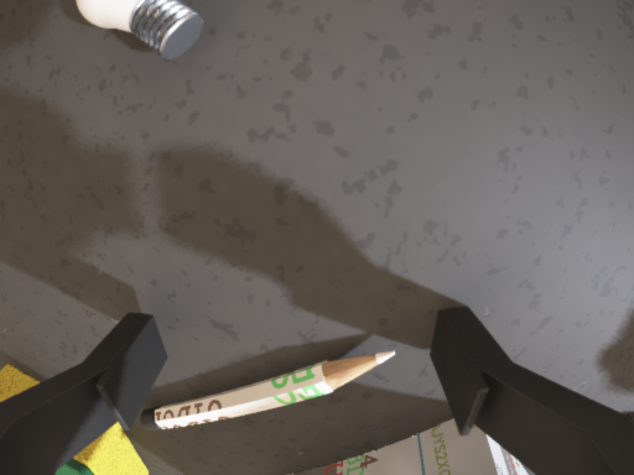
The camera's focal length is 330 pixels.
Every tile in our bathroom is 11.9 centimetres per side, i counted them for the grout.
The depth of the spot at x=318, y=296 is 8.6 centimetres.
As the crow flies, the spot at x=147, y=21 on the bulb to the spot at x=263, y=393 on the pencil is 10.3 centimetres.
